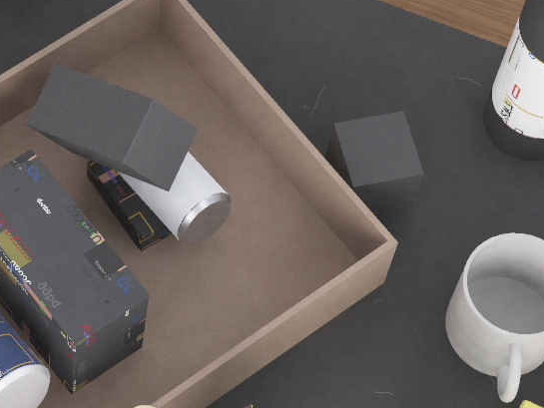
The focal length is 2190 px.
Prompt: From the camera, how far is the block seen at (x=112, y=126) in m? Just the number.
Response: 1.65

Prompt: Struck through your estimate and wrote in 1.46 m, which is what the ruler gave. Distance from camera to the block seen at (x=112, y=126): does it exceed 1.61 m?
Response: No

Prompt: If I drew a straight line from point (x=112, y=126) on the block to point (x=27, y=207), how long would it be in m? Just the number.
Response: 0.08

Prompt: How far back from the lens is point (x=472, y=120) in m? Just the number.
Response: 1.63

